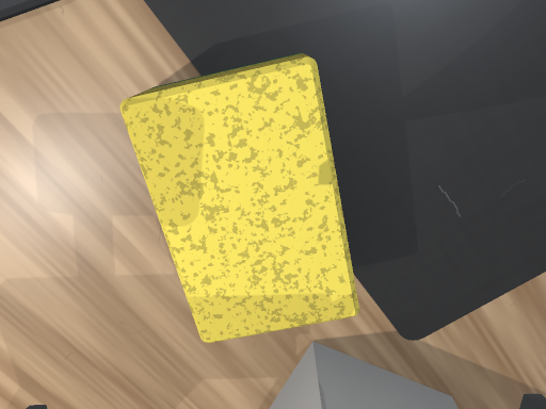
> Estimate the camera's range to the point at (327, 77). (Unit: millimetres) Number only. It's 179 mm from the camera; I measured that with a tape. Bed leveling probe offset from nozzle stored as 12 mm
179
